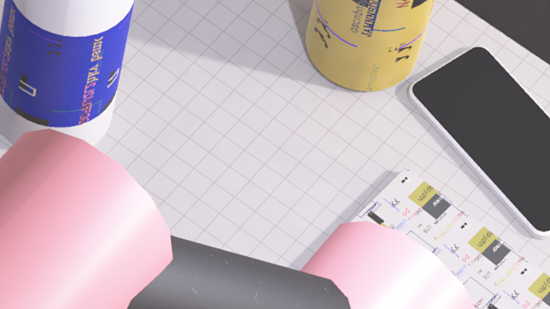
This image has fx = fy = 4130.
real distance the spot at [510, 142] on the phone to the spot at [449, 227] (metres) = 0.09
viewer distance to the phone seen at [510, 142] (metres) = 2.98
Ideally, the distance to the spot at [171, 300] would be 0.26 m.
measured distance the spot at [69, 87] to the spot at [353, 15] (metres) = 0.21
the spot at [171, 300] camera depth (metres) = 2.26
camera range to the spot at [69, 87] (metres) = 2.86
